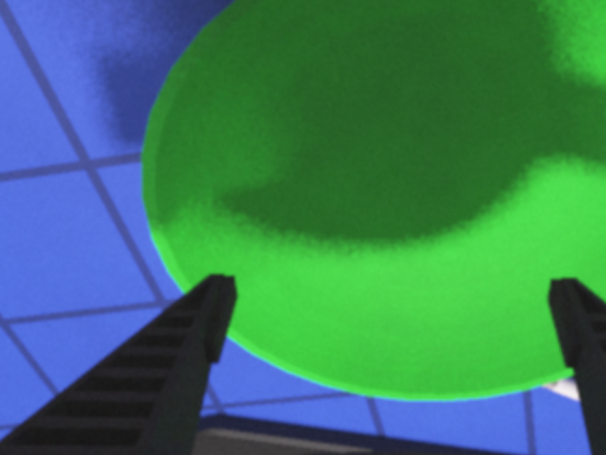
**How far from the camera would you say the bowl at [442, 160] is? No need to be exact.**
The camera is 0.16 m from the bowl at [442, 160].

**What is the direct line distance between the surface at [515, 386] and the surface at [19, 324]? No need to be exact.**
0.16 m or so.

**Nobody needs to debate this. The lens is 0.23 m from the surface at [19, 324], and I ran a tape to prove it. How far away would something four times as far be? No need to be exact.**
Going by the figure you gave, it's 0.92 m.

